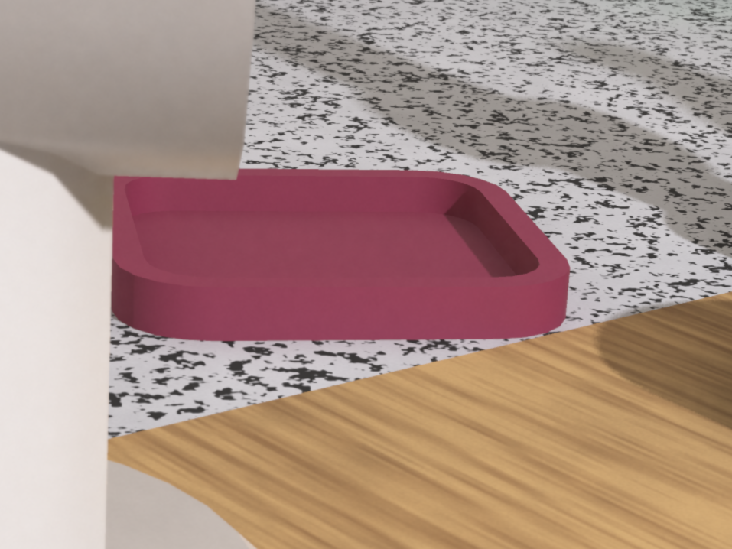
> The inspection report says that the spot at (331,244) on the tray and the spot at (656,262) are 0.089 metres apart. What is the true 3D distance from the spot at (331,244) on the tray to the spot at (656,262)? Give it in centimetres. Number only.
8.9
